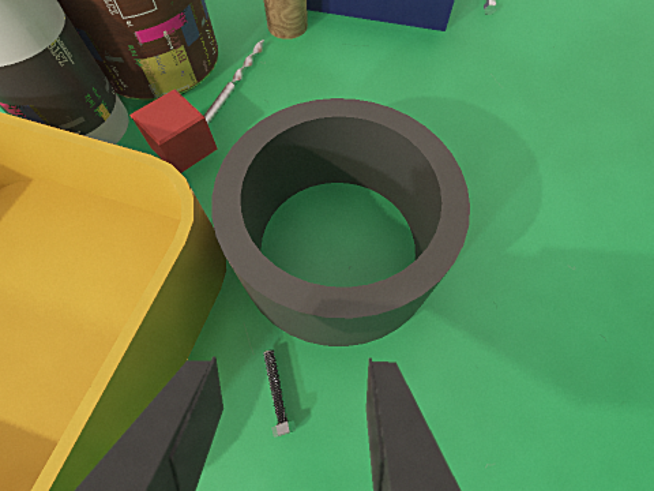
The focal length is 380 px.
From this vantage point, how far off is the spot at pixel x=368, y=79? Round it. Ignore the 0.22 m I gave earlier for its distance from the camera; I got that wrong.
0.24 m
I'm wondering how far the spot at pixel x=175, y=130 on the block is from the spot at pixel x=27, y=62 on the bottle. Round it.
0.06 m
